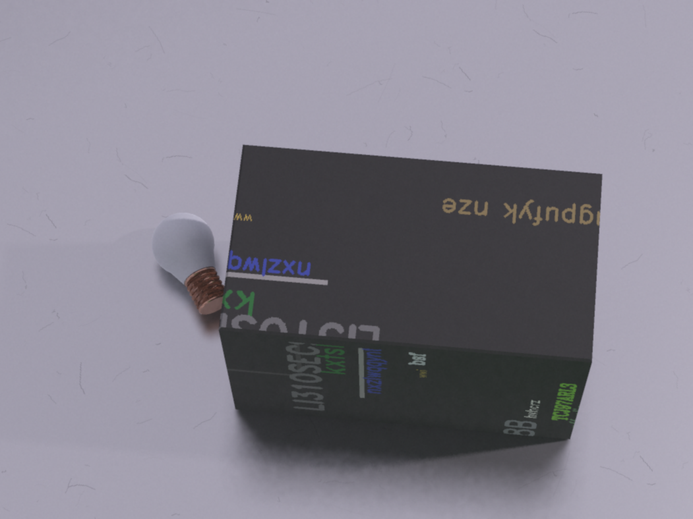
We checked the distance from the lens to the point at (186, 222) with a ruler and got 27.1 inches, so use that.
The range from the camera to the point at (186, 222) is 27.1 inches.
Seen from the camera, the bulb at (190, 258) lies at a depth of 27 inches.
